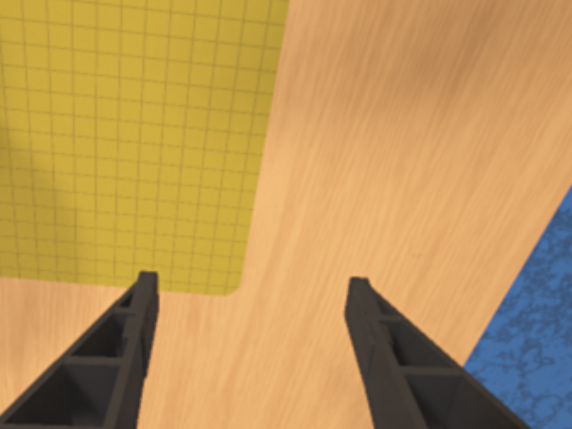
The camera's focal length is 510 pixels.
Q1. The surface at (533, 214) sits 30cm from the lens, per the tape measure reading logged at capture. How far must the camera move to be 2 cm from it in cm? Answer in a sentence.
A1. That would be 28 cm.

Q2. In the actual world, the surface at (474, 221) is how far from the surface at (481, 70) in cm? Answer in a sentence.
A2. The Euclidean distance from the surface at (474, 221) to the surface at (481, 70) measures 8.6 cm.

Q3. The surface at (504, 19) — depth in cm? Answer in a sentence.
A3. Relative to the camera, the surface at (504, 19) sits at a depth of 23.9 cm.

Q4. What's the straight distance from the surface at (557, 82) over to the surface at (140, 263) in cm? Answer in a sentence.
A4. As the crow flies, the surface at (557, 82) to the surface at (140, 263) is 23.1 cm.

